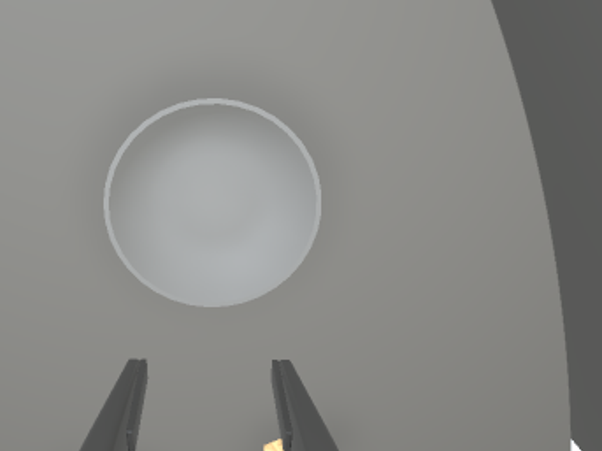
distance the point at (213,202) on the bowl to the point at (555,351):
31.7cm
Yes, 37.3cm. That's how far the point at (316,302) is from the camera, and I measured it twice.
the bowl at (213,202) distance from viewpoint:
33.2cm
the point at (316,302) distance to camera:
37.3cm
